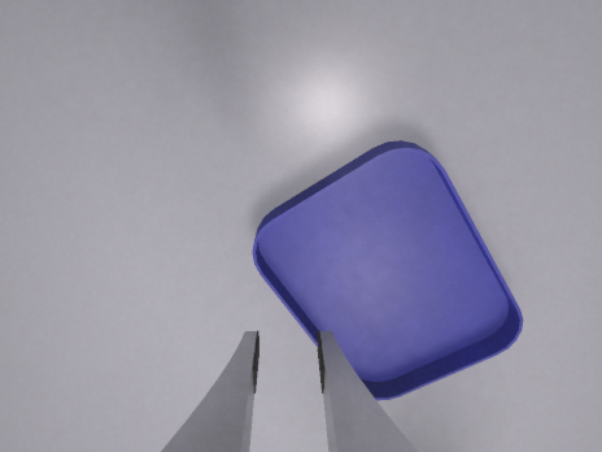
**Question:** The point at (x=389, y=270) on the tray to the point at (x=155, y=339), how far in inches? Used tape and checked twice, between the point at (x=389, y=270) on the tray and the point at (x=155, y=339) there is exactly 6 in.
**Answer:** 6

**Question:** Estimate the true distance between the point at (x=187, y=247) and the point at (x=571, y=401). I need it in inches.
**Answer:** 10

